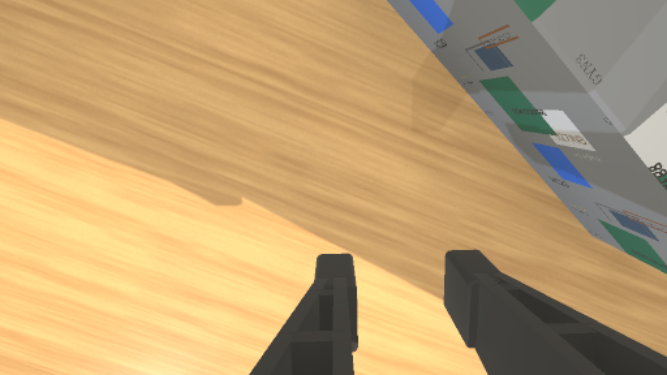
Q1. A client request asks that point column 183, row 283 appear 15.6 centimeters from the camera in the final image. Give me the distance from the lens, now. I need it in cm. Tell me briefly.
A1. 14 centimeters, roughly.

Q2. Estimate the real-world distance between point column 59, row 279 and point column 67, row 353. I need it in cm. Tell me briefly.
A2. roughly 3 centimeters

